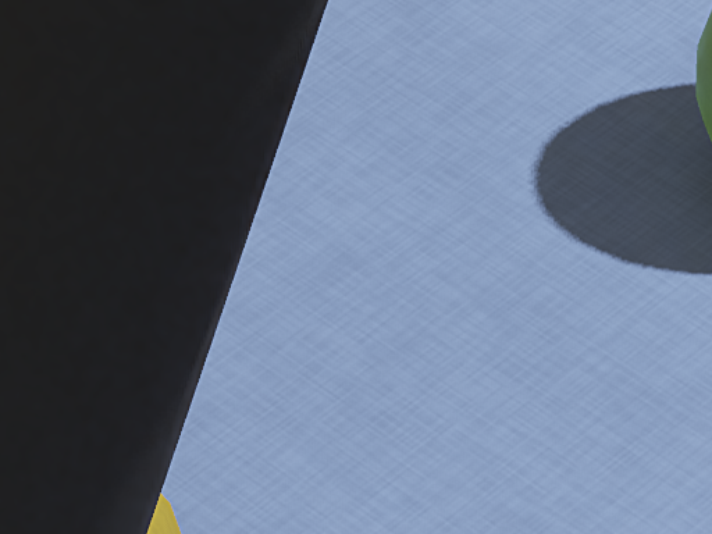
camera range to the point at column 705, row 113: 1.27 metres.
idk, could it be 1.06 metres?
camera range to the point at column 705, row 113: 1.27 metres.
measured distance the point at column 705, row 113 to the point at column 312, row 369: 0.13 metres.
